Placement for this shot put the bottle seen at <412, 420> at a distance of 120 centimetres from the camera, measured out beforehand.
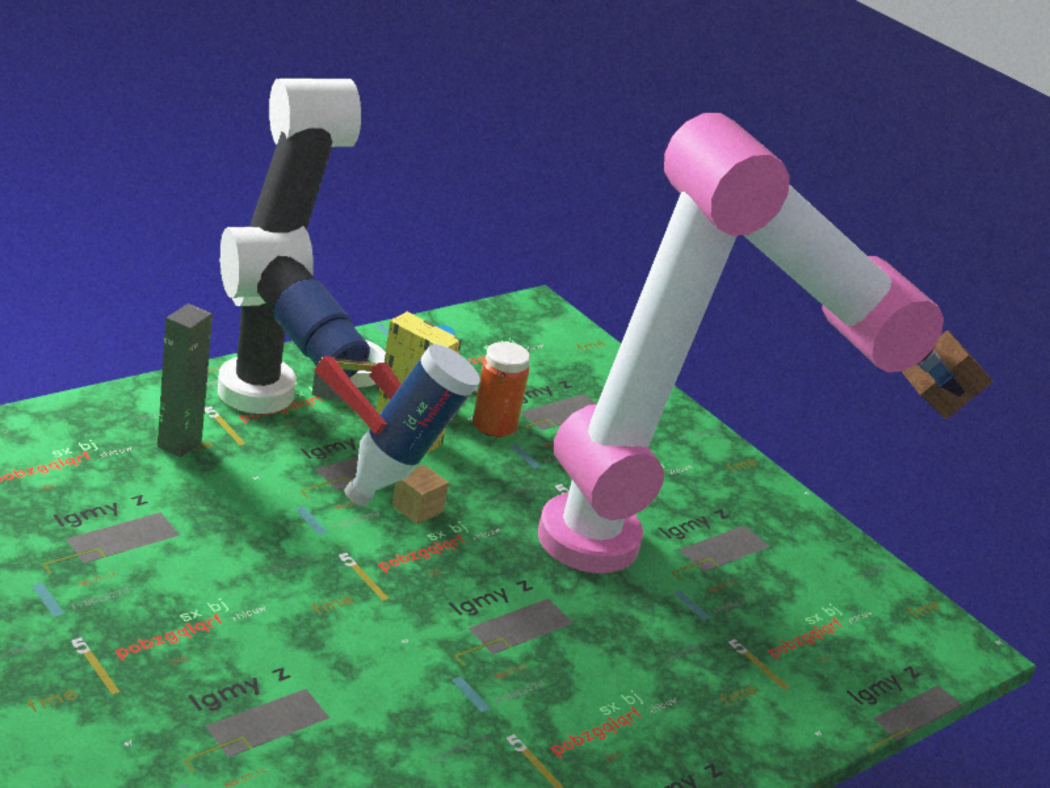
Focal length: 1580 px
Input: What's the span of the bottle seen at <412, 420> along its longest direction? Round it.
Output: 15 centimetres.
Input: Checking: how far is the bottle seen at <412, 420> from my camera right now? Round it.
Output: 120 centimetres.
